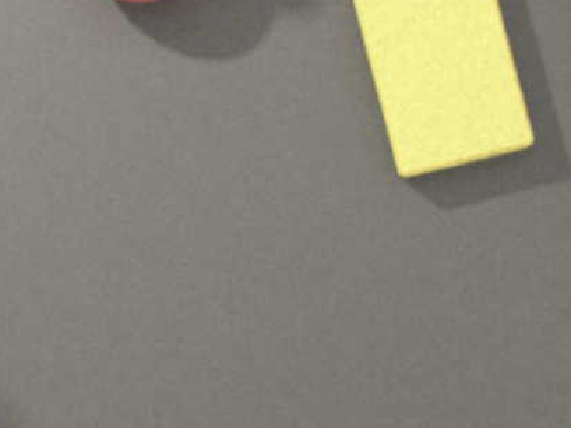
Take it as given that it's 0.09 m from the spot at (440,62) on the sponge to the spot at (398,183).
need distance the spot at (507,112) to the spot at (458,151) 0.04 m.
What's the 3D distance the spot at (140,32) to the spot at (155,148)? 0.08 m.
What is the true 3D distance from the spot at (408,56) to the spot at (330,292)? 0.17 m.
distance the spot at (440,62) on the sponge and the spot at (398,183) 0.09 m.
